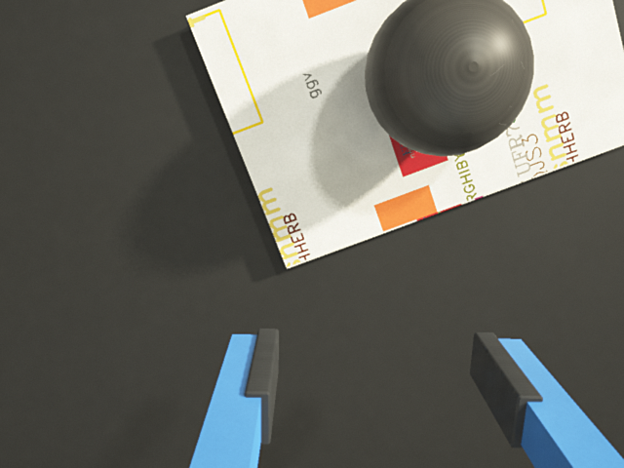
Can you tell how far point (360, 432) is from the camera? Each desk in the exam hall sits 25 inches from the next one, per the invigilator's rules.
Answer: 11.8 inches.
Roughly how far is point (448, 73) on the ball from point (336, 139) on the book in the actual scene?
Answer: 3.1 inches.
